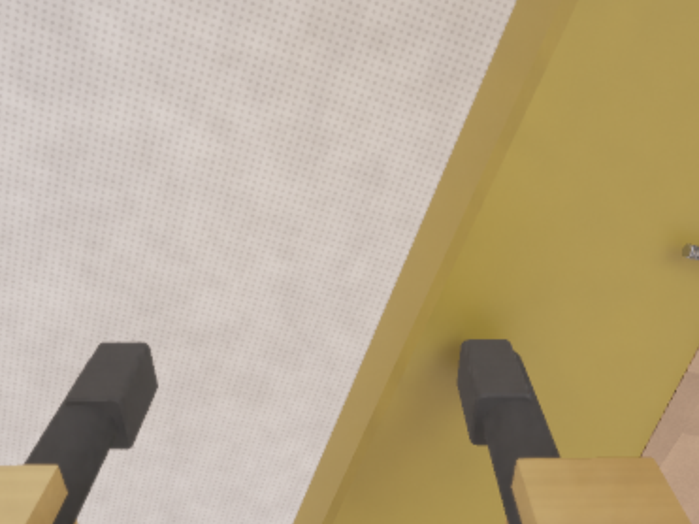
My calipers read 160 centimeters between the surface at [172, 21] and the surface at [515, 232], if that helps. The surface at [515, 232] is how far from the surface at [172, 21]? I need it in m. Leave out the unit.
1.6
